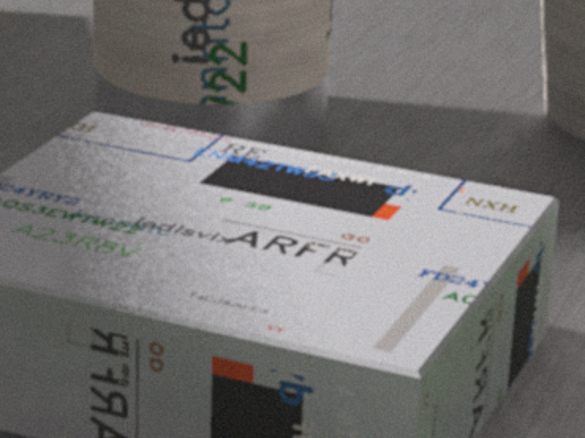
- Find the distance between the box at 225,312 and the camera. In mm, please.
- 310 millimetres.
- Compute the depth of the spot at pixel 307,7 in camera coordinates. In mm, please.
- 433 millimetres.
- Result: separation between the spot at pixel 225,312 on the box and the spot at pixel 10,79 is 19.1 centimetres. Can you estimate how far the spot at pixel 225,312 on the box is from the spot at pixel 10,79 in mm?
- 191 millimetres.
